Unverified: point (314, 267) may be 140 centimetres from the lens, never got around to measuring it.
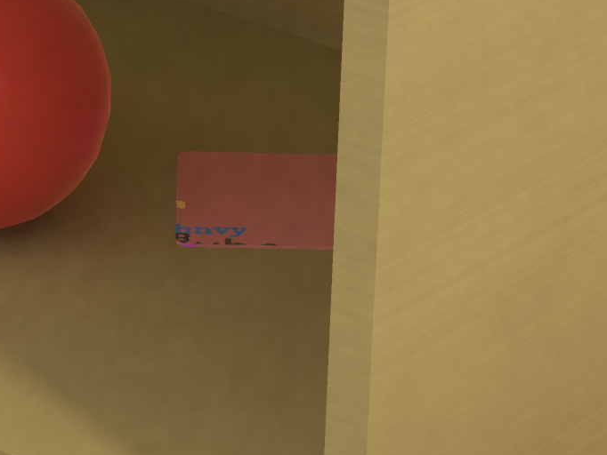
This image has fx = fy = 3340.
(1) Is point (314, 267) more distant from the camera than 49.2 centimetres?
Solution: Yes.
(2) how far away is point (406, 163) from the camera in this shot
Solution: ~60.3 centimetres.
